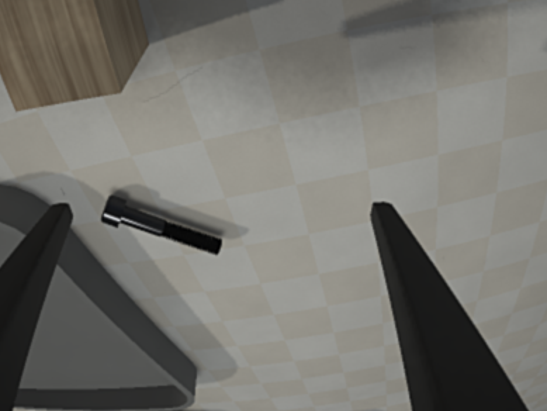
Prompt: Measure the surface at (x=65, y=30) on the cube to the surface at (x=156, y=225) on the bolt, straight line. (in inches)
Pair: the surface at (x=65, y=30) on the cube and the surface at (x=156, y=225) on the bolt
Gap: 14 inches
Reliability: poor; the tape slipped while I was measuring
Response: 3.8

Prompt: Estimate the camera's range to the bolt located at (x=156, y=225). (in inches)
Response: 6.9

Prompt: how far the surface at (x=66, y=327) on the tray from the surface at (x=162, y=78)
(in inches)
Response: 7.2

